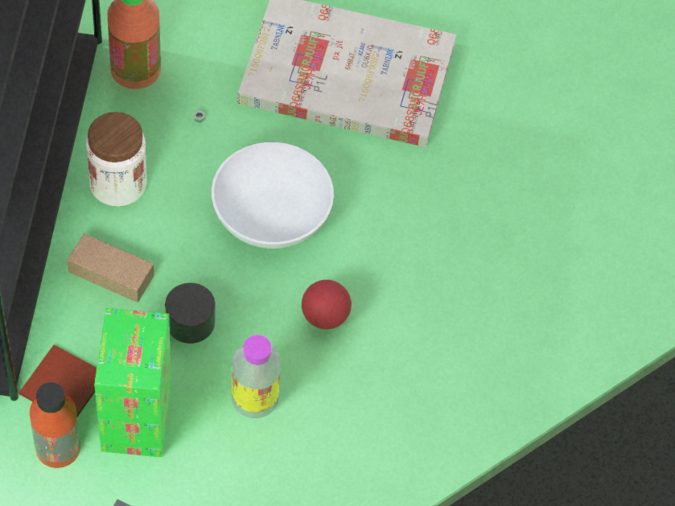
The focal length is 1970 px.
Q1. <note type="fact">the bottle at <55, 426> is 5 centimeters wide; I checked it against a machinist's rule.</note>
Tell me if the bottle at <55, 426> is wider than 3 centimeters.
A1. Yes.

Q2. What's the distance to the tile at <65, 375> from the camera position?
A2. 228 centimeters.

